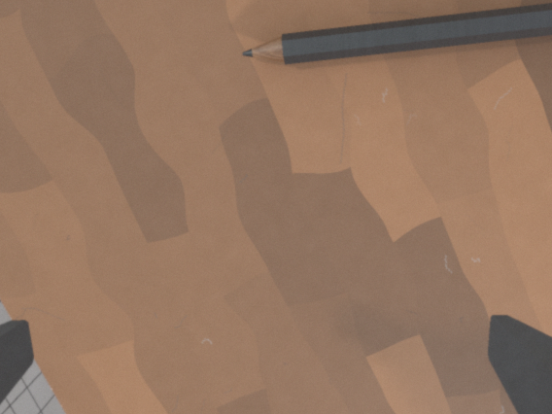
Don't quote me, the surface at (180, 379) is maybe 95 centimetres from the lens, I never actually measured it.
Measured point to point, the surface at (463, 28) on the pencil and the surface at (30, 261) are 17 centimetres apart.
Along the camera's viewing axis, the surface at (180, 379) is 21 centimetres out.
